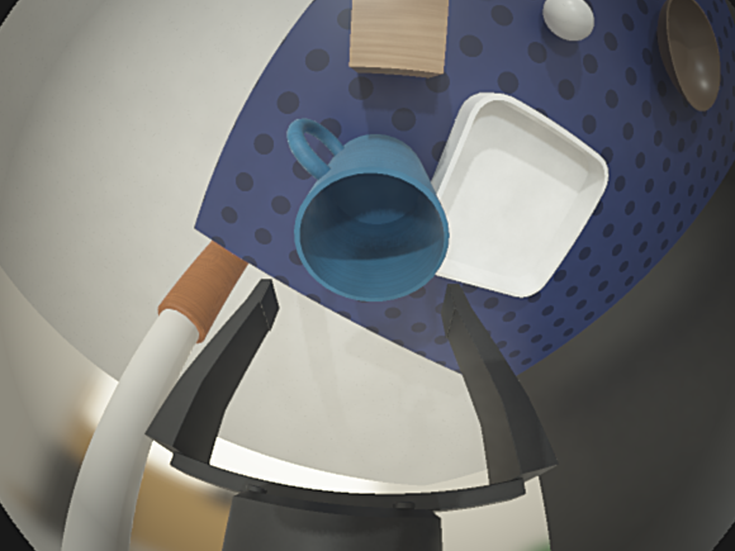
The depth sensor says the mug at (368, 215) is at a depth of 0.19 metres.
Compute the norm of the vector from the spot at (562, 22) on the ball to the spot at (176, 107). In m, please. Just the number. 0.865
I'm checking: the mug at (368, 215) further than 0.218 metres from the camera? no
